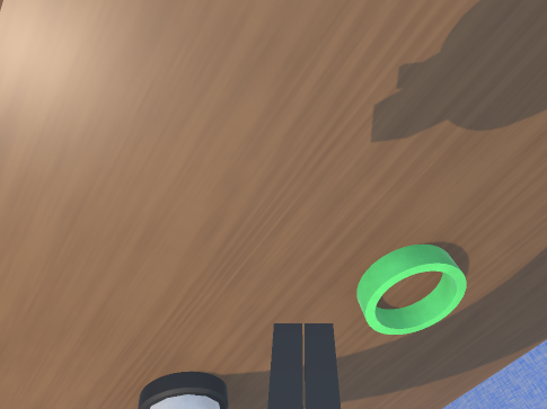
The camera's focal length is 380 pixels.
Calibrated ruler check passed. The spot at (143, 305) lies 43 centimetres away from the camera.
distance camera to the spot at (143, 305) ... 43 centimetres
